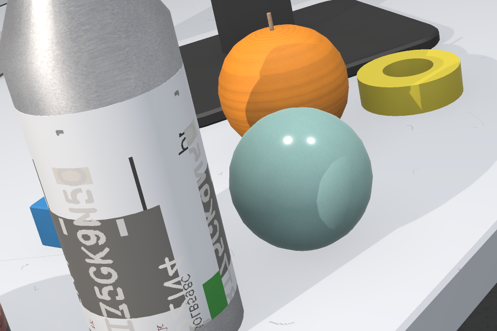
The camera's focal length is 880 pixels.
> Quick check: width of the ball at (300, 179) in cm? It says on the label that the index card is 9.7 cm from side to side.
6.4
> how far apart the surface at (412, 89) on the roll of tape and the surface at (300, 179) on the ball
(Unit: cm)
17.7
